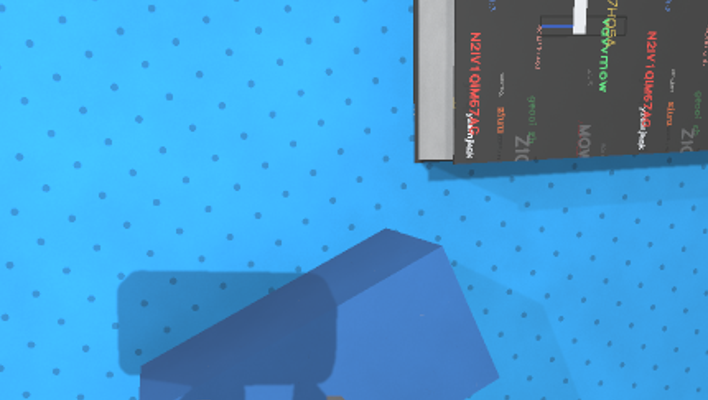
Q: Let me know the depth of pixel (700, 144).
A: Approx. 25.9cm.
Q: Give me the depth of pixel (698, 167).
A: Approx. 30.5cm.
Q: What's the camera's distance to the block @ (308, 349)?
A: Approx. 18.7cm.
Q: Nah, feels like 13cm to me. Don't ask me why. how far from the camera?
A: Approx. 18.7cm.
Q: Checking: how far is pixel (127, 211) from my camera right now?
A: Approx. 20.7cm.
